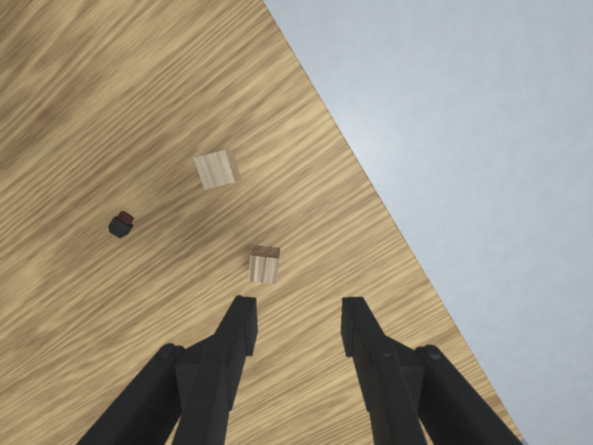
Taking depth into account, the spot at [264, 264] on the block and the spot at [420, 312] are 20 cm apart.
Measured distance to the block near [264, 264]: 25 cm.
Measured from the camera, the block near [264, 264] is 25 cm away.
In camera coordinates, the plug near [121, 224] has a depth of 26 cm.
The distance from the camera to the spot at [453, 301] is 107 cm.
